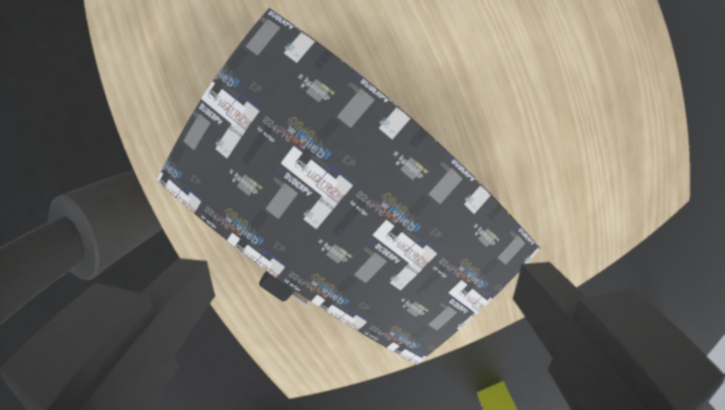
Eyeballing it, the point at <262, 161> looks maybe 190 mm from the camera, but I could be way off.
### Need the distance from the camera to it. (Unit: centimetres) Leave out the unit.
13.9

